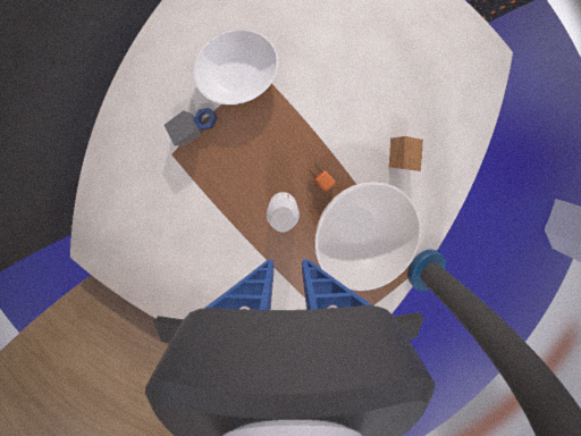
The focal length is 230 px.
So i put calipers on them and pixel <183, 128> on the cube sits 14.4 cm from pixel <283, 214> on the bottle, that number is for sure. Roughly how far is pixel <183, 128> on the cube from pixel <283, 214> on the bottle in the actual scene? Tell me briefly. Straight line: 14.4 cm.
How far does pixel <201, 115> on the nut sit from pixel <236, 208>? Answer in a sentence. I get 12 cm.
